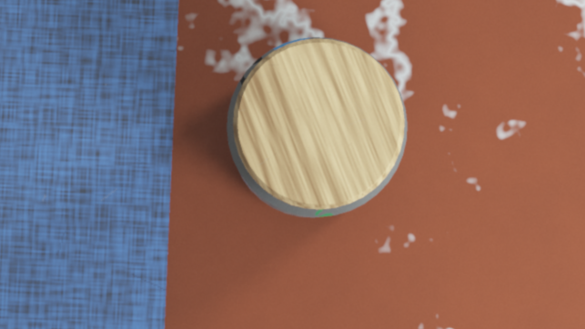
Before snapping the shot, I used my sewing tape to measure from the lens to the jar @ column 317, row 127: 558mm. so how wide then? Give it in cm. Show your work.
Distance from the camera = 55.8 cm (from the question)
Endpoints: (236, 167), (397, 87)
Size in the image = sqrt((397 - 236)^2 + (167 - 87)^2) = 180 px
Focal length ≈ 1290 px
True size = distance from the camera * size in the image / focal length = 55.8 * 180 / 1290 = 7.8 cm
